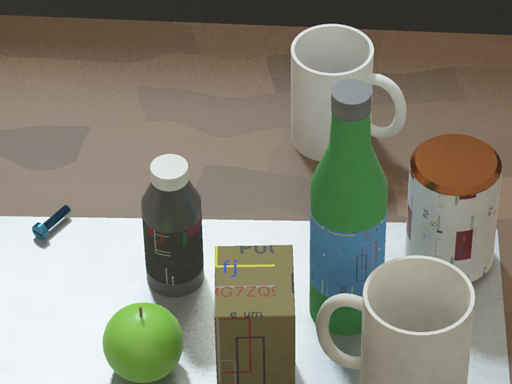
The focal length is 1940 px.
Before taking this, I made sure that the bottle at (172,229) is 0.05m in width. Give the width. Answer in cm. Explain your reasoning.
Actual size ≈ 5.0 cm (your figure)
So the width is 5.0 cm.
